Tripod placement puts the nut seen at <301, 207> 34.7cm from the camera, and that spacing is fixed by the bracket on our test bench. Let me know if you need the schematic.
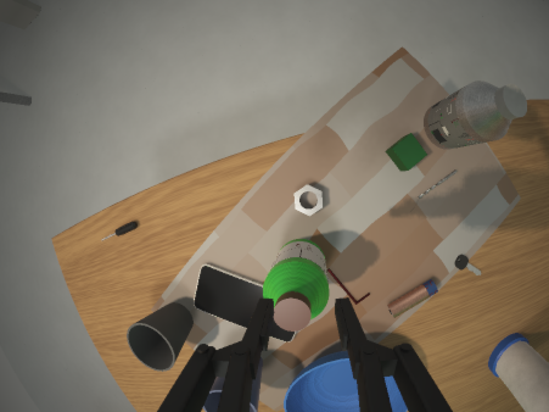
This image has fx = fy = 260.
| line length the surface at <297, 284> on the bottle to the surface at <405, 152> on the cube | 21.3cm |
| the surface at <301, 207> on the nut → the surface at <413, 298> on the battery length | 21.1cm |
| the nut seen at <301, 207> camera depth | 34.7cm |
